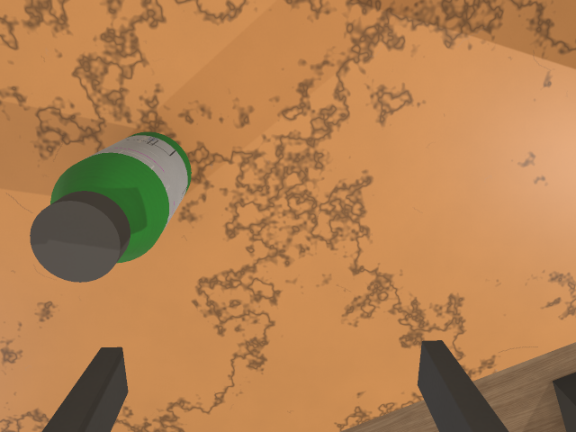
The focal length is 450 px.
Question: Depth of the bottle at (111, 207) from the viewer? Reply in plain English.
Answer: It's 160 mm away.

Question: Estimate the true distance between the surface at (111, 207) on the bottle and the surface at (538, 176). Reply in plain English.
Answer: Roughly 247 mm in a straight line.

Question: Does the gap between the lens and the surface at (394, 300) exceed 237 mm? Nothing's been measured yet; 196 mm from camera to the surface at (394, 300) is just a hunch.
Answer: Yes.

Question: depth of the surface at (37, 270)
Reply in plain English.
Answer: It's roughly 278 mm from the lens.

